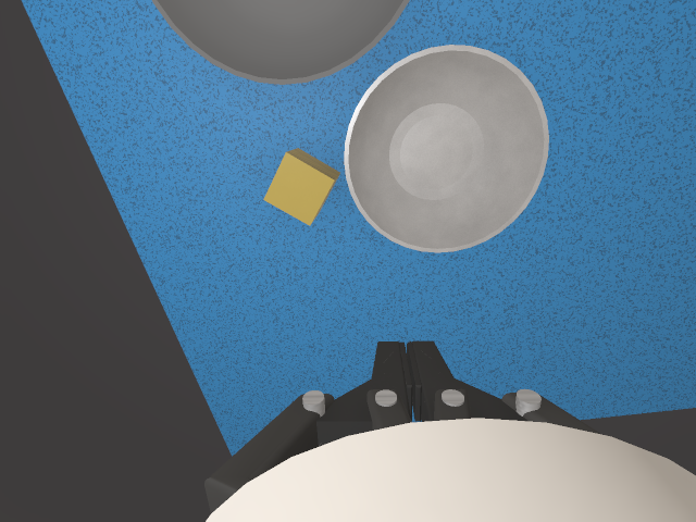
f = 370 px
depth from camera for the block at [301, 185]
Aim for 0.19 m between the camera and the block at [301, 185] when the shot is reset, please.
approximately 0.257 m
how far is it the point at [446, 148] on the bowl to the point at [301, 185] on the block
approximately 0.11 m
